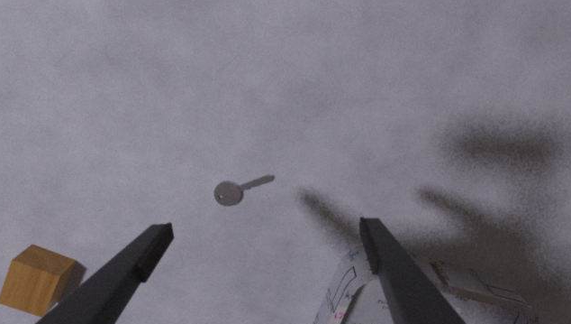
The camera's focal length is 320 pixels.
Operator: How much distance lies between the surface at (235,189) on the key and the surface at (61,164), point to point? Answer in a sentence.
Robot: The 3D distance between the surface at (235,189) on the key and the surface at (61,164) comes to 0.135m.
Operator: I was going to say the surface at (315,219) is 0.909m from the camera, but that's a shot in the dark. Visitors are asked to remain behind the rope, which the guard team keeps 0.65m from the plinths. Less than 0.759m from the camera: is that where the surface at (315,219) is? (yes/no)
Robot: Yes.
